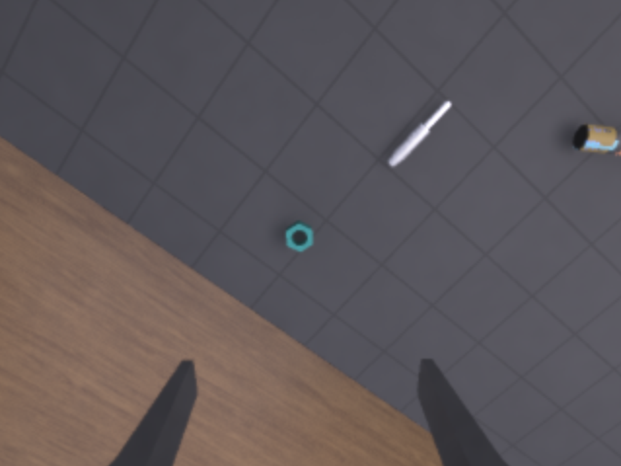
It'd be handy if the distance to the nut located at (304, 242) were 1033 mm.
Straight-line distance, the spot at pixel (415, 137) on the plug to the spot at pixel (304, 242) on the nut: 90 mm.
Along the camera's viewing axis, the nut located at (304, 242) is 272 mm out.
